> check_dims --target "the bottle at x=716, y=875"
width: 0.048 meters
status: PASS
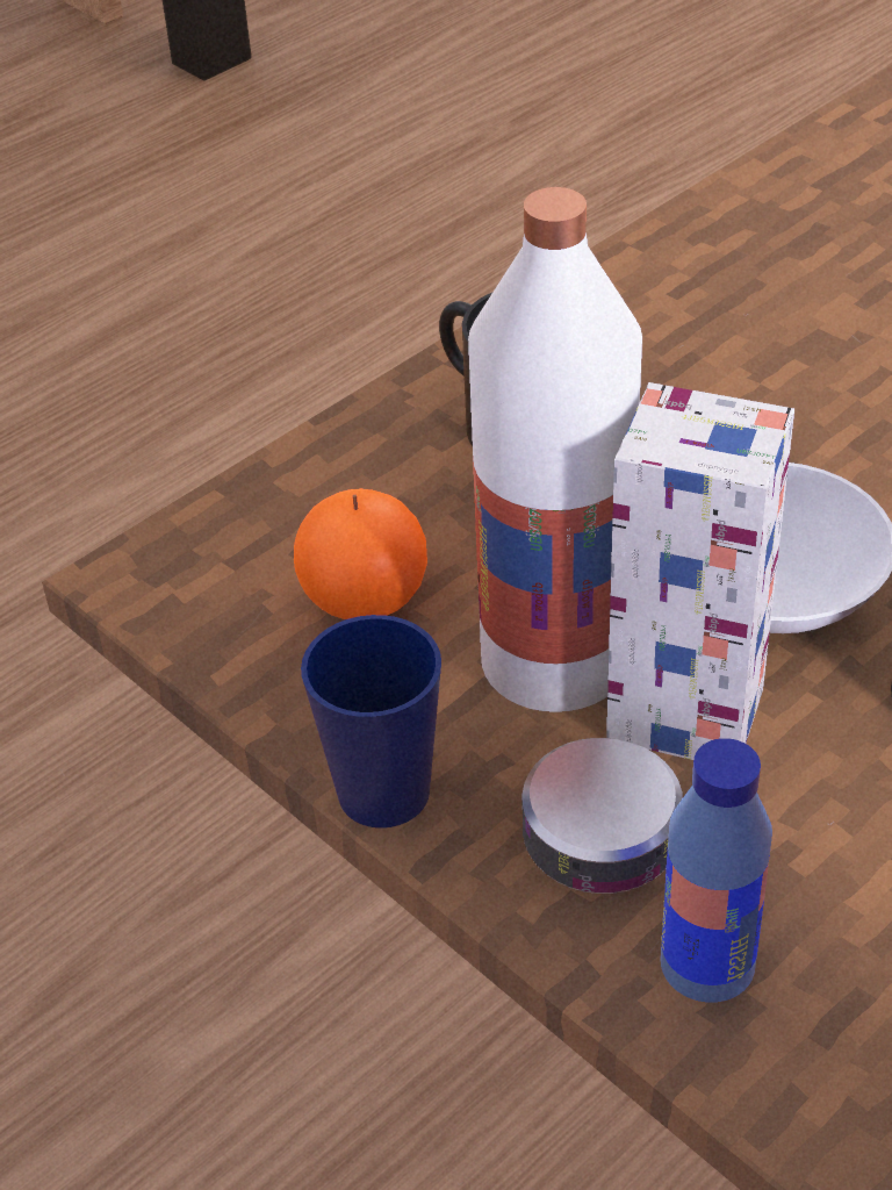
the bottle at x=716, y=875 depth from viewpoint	0.889 meters
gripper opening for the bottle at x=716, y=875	0.048 meters
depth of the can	1.008 meters
